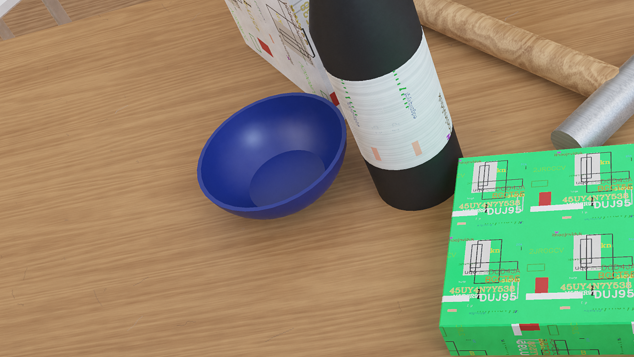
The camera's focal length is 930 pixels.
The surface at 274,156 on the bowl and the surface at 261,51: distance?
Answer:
Approximately 11.5 cm
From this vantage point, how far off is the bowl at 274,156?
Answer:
Approximately 66.6 cm
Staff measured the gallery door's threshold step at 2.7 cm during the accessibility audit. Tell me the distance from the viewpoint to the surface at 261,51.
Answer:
Approximately 74.2 cm
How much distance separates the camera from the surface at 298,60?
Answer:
Approximately 66.5 cm
